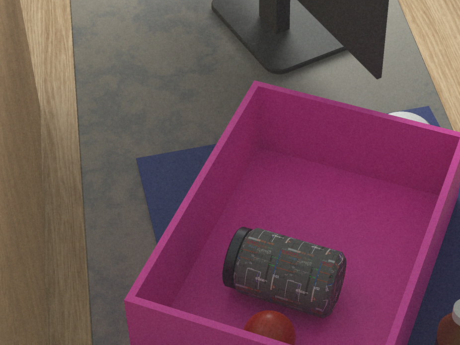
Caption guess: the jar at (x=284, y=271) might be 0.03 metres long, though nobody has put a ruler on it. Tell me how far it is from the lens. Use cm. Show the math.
Physical size ≈ 14.7 cm
Opposite edges: (226, 254), (341, 287)
Apparent size = √((341 − 226)² + (287 − 254)²) = 120 px
Focal length ≈ 1100 px
Depth = focal length × physical size ÷ apparent size = 1100 × 14.7 ÷ 120 = 134.8 cm
